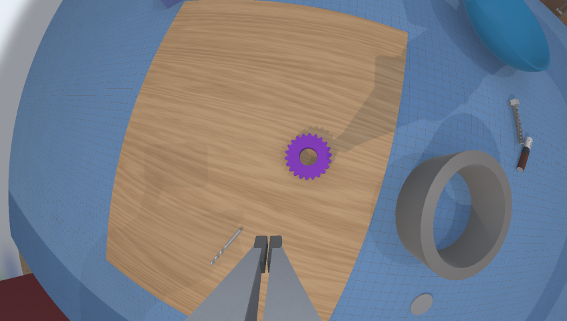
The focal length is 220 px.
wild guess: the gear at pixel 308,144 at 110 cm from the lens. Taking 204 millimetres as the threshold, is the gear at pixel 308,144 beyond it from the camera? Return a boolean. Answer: false
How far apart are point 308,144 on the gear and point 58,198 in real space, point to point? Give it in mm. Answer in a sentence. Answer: From point 308,144 on the gear to point 58,198 it is 406 millimetres.
